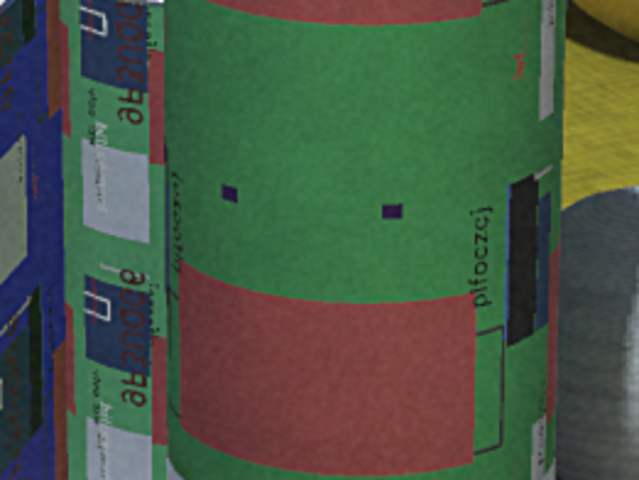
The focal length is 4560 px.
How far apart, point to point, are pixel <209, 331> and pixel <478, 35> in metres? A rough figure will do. Roughly 0.08 m in a straight line.
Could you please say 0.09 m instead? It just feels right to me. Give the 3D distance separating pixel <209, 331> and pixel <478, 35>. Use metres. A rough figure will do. approx 0.08 m
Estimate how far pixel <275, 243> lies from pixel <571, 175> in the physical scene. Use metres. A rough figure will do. Around 0.32 m, point to point.
